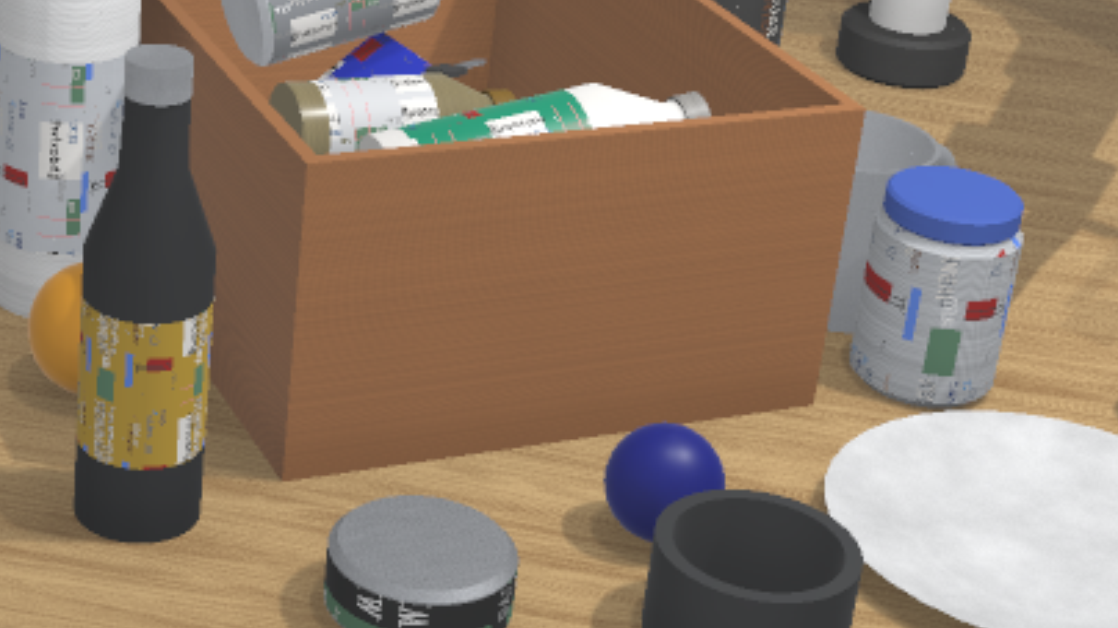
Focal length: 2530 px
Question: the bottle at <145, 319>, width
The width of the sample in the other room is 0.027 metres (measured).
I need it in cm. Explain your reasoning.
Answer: Distance from the camera ≈ 113.2 cm
Edge pixels: (81, 290), (211, 297)
Size in the image = √((211 − 81)² + (297 − 290)²) = 130 px
True size = distance from the camera × size in the image ÷ focal length = 113.2 × 130 ÷ 2530 = 5.8 cm
